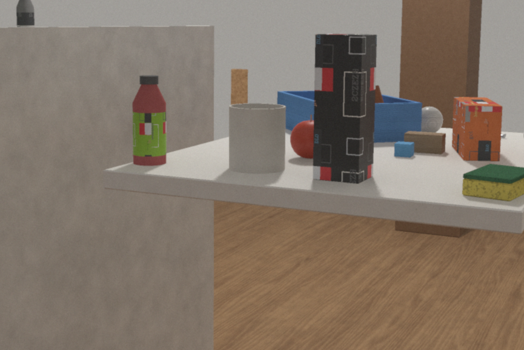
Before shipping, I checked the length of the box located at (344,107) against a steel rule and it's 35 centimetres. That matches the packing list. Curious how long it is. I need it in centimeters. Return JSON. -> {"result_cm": 35}
